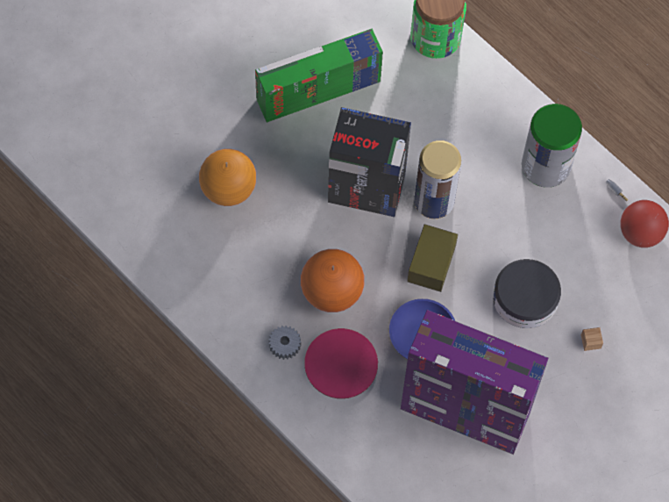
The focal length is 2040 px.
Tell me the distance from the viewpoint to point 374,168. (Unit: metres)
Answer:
2.55 m
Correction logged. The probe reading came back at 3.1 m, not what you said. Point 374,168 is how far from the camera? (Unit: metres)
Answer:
3.1 m
